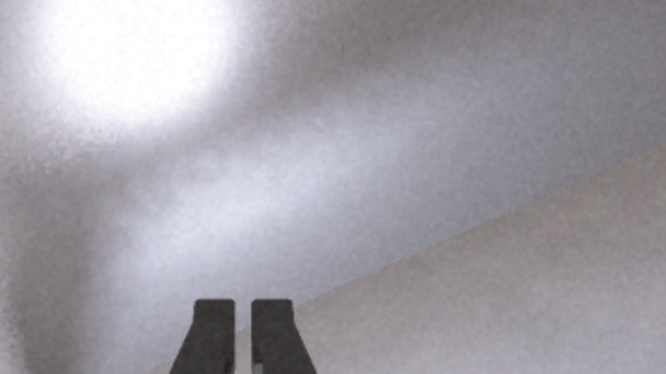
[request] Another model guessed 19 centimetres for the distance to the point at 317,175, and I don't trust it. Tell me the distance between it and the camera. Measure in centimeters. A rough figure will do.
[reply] 54 centimetres
